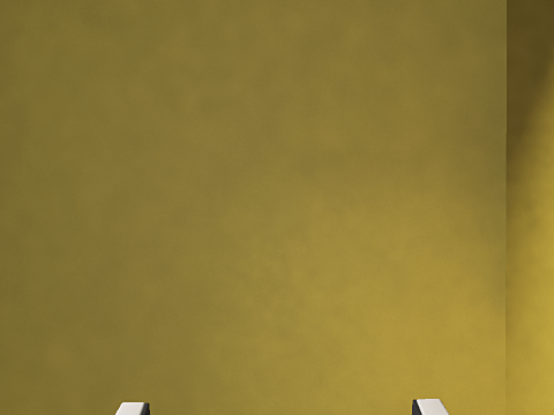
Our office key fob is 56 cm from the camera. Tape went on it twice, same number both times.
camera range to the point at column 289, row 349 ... 18.7 cm
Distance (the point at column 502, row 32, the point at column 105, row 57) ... 12.8 cm
